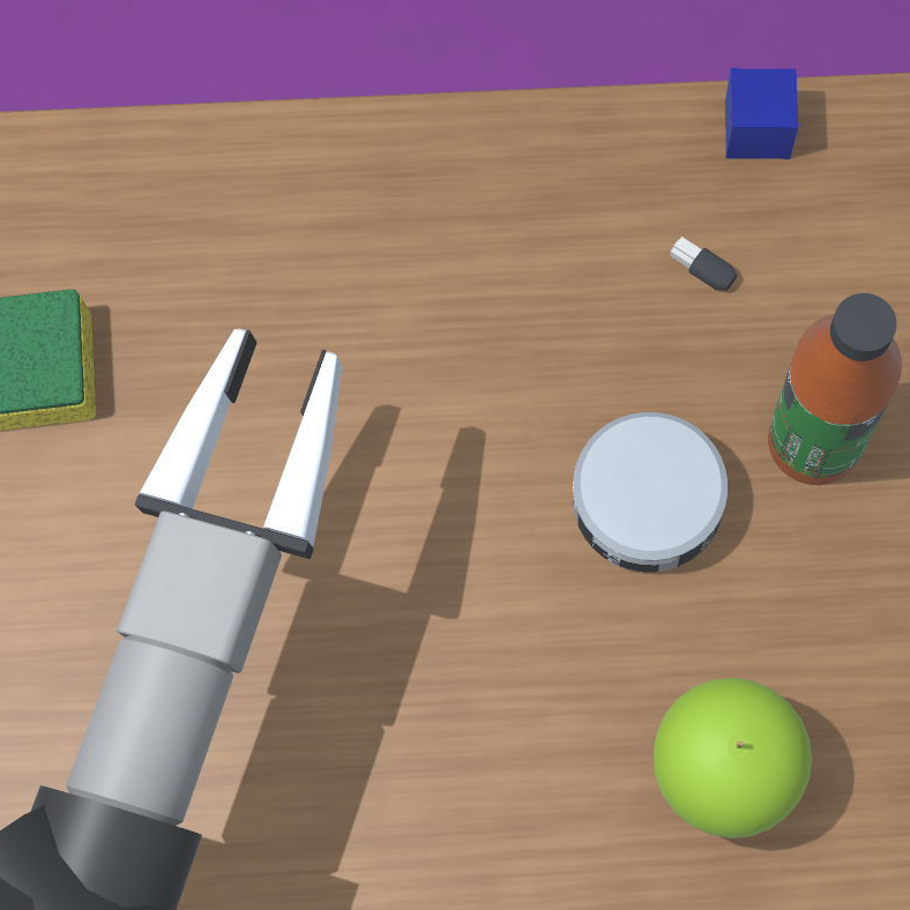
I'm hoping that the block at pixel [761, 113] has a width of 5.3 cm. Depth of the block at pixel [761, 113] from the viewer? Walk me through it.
Real size ≈ 4.2 cm
Edge pixels: (725, 113), (797, 113)
Apparent size = 797 − 725 = 72 px
Focal length ≈ 1730 px
Distance = focal length × real size / apparent size = 1730 × 4.2 / 72 = 100.9 cm
